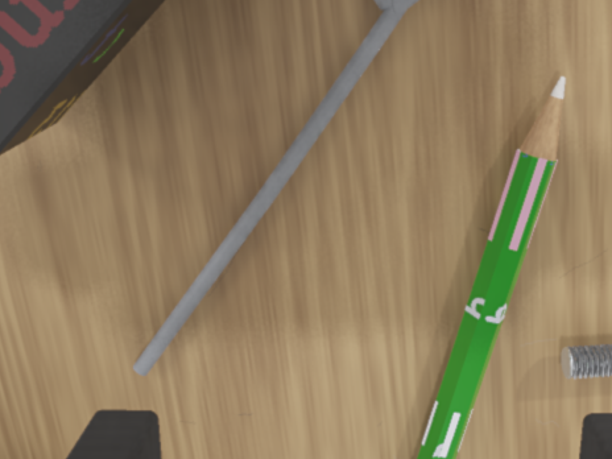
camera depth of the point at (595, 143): 17.6 cm.
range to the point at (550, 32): 16.9 cm.
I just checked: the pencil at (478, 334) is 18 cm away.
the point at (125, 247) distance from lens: 18.3 cm.
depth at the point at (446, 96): 17.3 cm.
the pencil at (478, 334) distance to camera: 18 cm.
